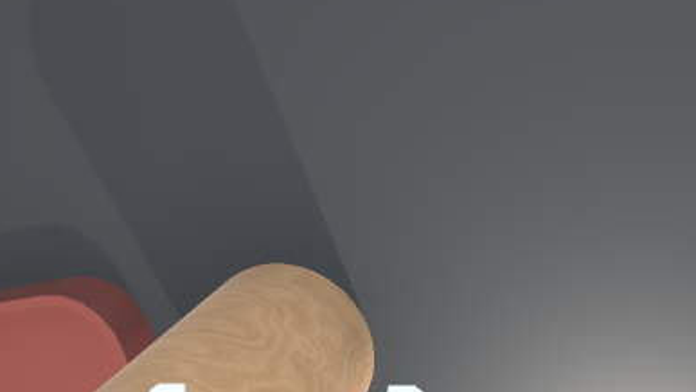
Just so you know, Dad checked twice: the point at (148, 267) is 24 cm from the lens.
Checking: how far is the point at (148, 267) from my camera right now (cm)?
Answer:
24 cm
